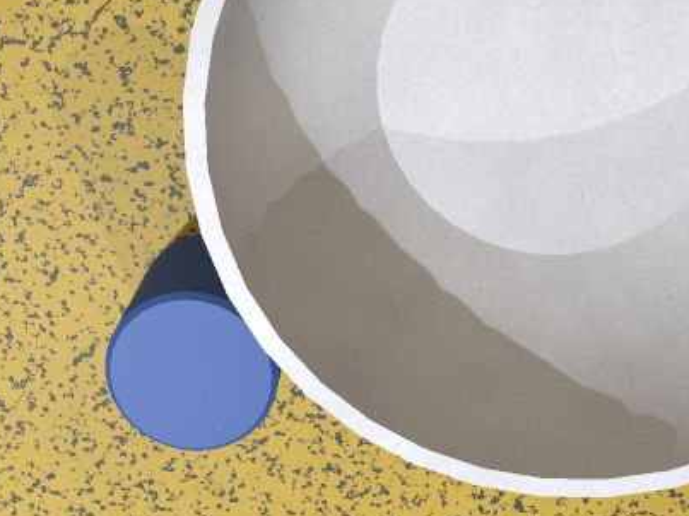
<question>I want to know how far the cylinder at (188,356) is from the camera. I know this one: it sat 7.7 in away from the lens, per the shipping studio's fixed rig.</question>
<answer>7.7 in</answer>
